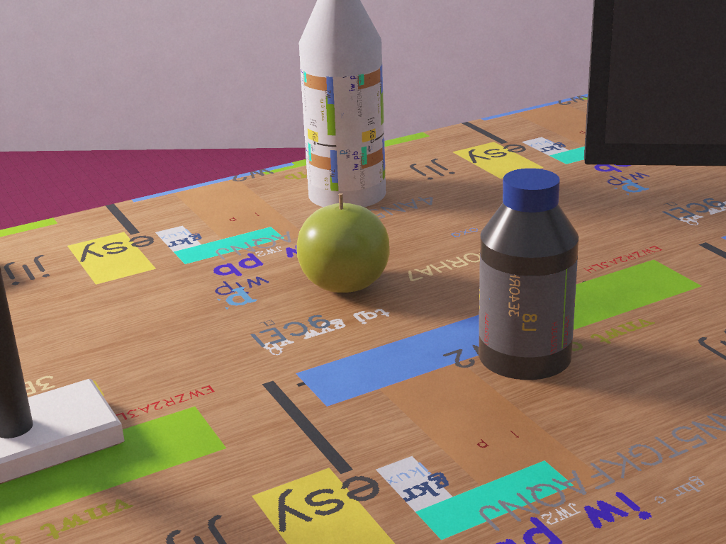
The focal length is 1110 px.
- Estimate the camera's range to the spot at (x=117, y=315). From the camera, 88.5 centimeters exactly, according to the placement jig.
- 88.5 centimeters
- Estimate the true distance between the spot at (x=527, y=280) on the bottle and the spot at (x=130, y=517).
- about 29.8 centimeters
